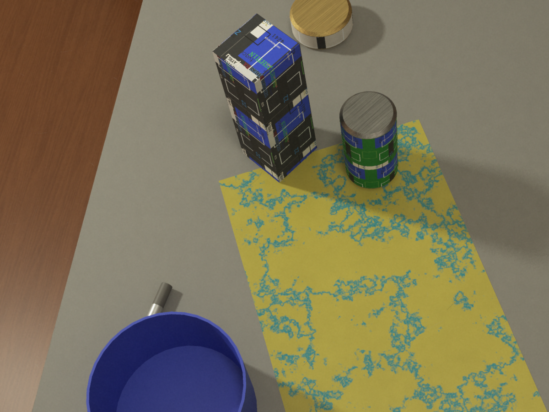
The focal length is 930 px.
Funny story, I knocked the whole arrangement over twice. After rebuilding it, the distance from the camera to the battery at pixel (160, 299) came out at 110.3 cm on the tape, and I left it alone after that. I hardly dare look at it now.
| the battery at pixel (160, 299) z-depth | 110.3 cm |
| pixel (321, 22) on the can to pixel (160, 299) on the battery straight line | 43.4 cm |
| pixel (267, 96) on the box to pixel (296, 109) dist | 7.3 cm |
